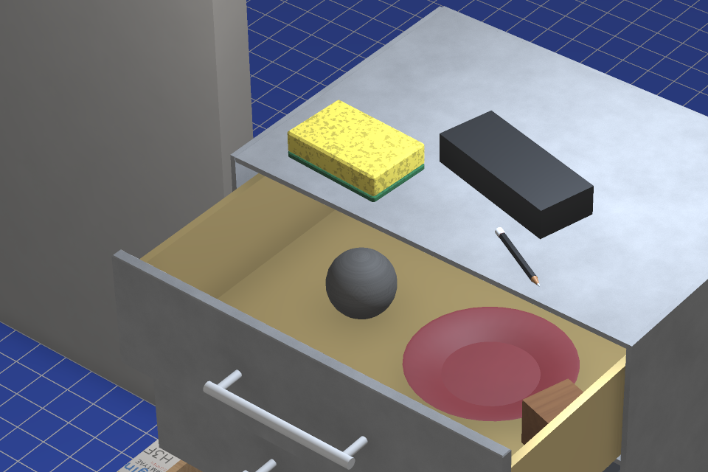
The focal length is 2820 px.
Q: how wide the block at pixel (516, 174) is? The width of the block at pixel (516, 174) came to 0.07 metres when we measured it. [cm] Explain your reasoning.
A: Physical size = 7.0 cm, as given
There's nothing to calculate: the width is 7.0 cm.
